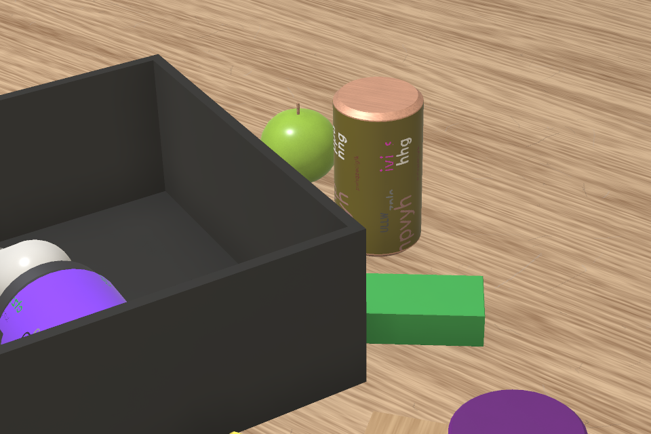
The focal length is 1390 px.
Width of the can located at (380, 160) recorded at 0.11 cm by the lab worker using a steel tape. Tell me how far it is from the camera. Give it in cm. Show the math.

0.11 cm can't be right, so I'll go by the picture.
Real size ≈ 6.5 cm
Edges: (333, 166), (422, 166)
Size in the image = 422 − 333 = 89 px
Distance = focal length × real size / size in the image = 1390 × 6.5 / 89 = 101.5 cm
